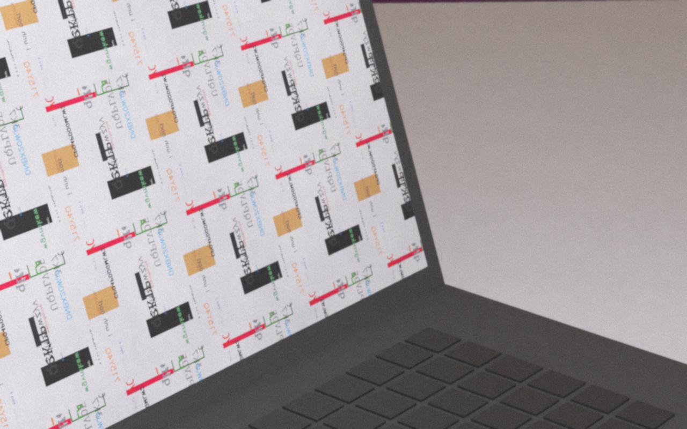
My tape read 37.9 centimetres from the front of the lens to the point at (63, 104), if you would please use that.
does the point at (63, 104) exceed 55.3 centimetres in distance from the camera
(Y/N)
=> N
